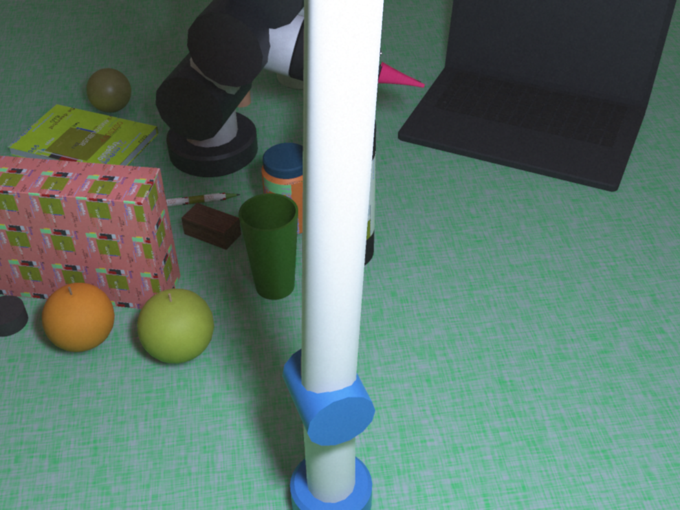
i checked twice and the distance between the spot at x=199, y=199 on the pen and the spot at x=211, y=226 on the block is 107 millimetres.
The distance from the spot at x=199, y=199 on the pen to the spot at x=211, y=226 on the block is 107 millimetres.
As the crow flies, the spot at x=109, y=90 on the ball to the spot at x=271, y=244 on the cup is 580 millimetres.
